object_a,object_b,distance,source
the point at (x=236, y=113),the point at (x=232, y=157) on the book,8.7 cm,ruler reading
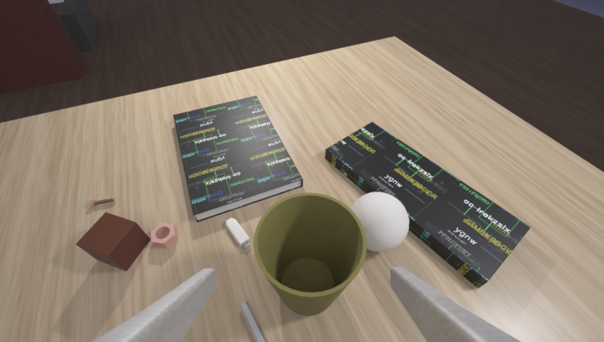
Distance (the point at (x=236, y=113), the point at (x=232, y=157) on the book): 8.7 cm
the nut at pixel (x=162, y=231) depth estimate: 28.3 cm
